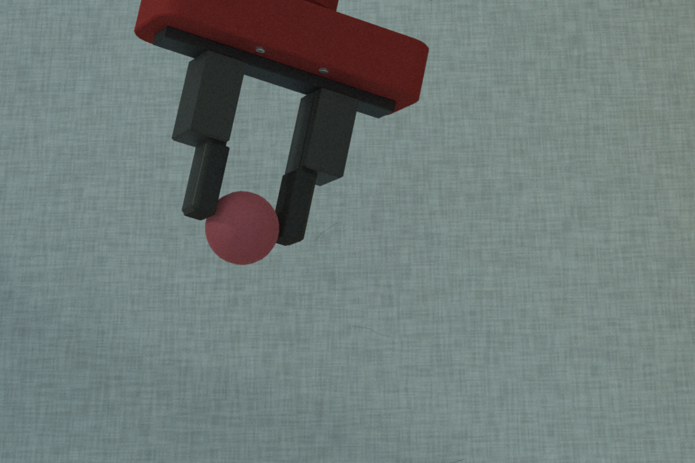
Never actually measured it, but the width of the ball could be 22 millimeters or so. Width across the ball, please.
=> I'd estimate 32 millimeters.
